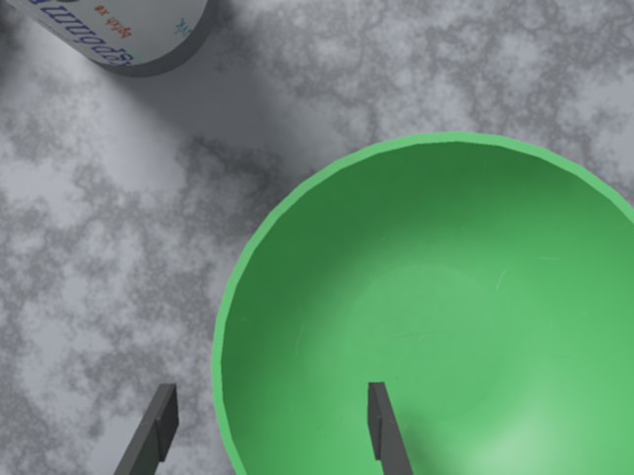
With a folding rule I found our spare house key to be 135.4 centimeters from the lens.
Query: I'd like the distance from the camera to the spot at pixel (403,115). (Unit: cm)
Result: roughly 19.4 centimeters
